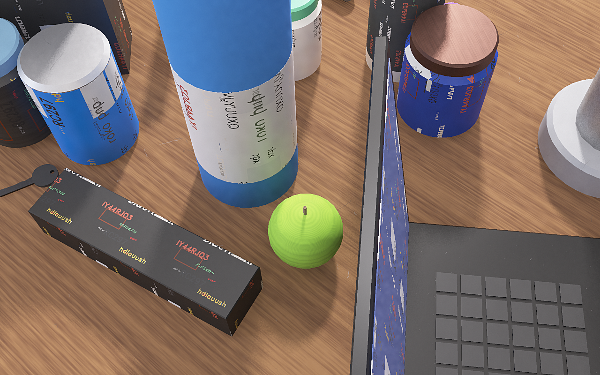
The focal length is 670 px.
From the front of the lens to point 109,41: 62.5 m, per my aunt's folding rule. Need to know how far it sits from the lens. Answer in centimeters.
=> It looks closer to 62.5 cm, so I'd double-check that 62.5 m.
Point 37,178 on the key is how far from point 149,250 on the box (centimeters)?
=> about 15.3 cm
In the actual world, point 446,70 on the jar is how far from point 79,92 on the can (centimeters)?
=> about 28.9 cm
